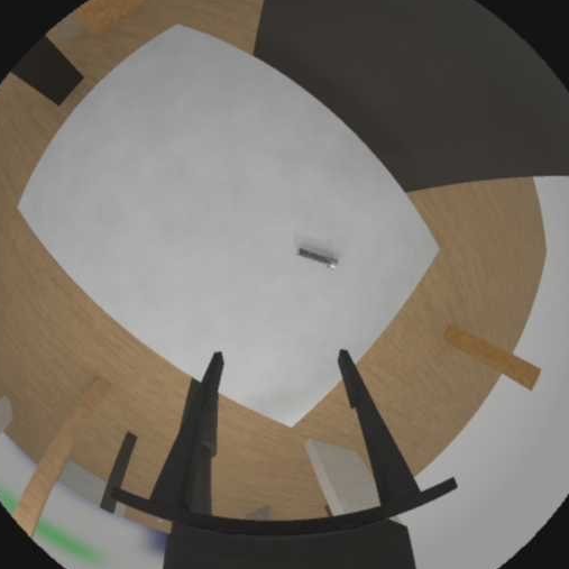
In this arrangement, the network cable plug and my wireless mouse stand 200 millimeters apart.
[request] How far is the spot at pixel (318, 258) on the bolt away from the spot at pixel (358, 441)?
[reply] 1993 millimeters
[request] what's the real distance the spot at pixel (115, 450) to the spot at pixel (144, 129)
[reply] 2200 millimeters
